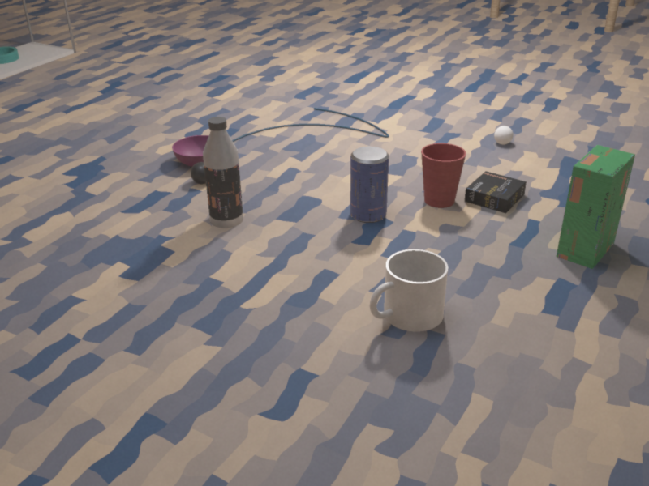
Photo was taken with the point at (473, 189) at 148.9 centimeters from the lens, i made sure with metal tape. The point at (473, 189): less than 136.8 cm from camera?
no

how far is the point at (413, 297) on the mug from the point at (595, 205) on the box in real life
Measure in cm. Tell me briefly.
38.3 cm

